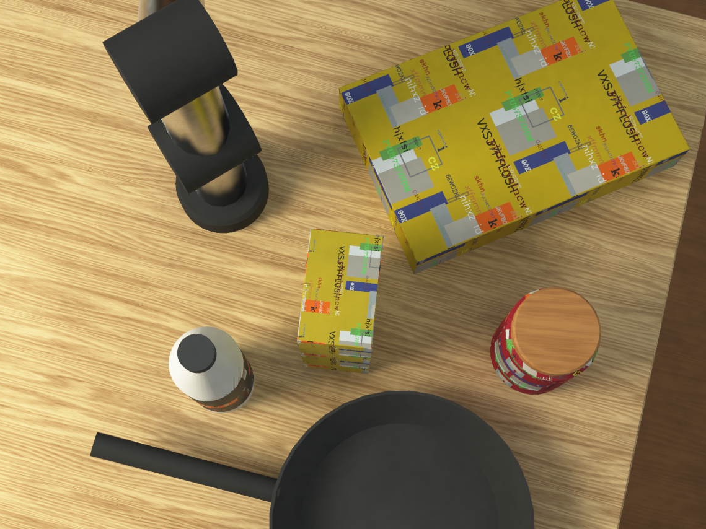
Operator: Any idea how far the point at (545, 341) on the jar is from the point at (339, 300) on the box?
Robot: Straight line: 18 centimetres.
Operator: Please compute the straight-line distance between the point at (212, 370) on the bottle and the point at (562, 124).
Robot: 42 centimetres
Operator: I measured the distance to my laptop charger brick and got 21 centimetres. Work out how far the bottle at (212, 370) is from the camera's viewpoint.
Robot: 90 centimetres from the camera.
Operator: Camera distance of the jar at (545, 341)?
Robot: The camera is 94 centimetres from the jar at (545, 341).
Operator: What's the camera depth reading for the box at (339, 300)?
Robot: Depth: 92 centimetres.
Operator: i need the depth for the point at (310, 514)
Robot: That's 104 centimetres.
